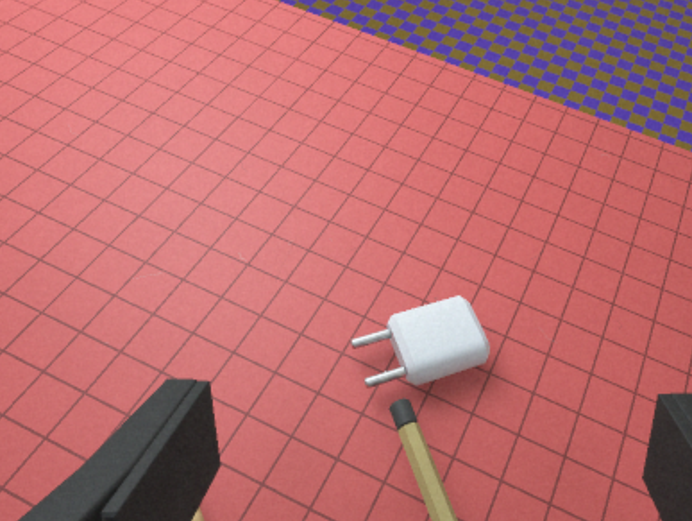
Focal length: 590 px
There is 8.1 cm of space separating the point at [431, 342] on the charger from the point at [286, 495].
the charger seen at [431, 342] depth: 24.3 cm
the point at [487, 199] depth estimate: 31 cm
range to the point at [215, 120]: 34.6 cm
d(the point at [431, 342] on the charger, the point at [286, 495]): 8.1 cm
